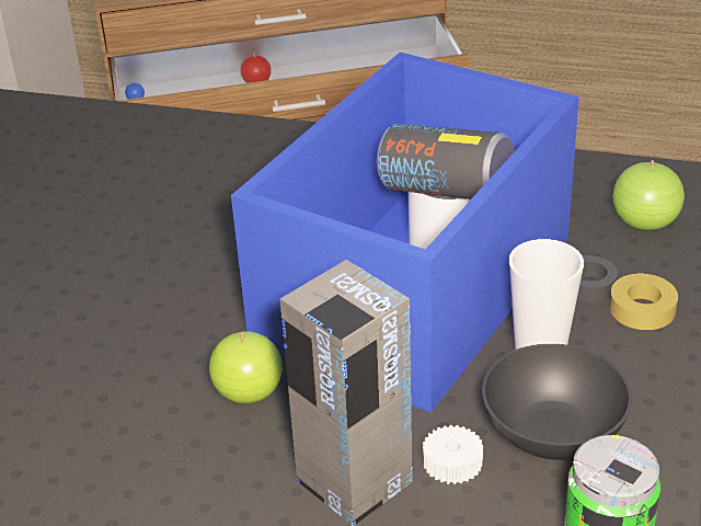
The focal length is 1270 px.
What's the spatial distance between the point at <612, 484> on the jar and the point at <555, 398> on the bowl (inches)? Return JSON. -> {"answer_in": 8.4}
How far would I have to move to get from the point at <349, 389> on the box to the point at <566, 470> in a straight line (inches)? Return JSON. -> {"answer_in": 9.3}
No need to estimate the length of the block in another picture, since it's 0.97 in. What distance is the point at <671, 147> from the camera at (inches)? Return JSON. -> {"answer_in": 125.3}
